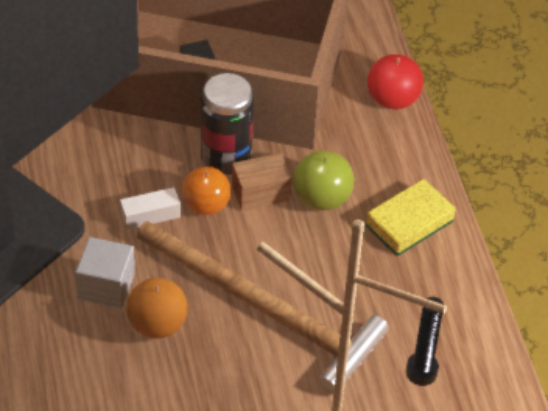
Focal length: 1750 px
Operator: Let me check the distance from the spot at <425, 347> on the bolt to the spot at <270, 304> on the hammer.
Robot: Approx. 0.45 m.
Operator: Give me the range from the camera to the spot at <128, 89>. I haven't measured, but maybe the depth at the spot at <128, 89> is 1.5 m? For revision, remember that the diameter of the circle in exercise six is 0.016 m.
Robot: Approx. 2.28 m.
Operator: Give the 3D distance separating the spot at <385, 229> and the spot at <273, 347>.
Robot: Approx. 0.21 m.
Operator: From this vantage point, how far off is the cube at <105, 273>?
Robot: Approx. 2.07 m.
